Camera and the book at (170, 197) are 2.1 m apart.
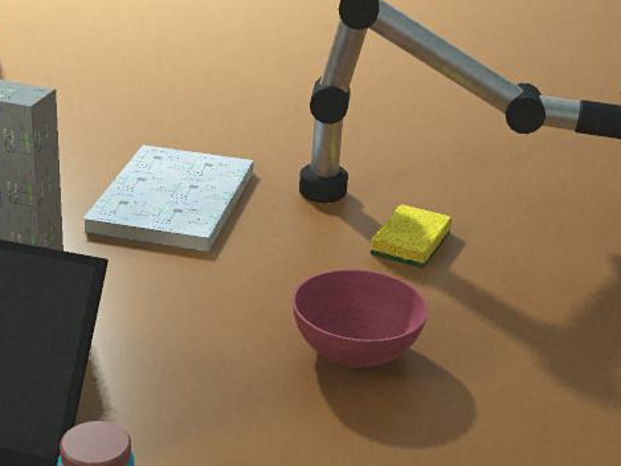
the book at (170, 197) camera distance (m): 2.1
